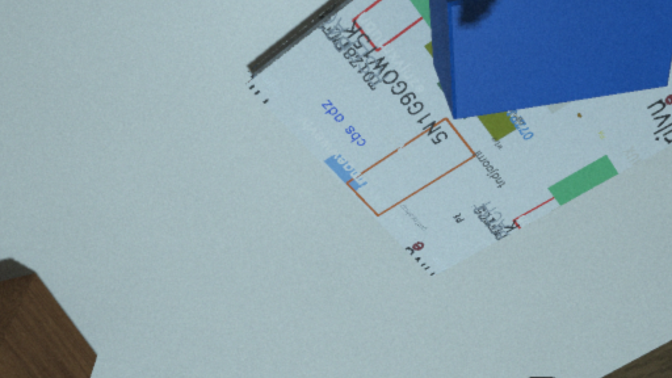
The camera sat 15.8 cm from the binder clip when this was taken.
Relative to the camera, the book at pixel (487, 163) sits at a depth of 25.9 cm.
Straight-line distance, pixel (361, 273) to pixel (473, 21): 15.3 cm.
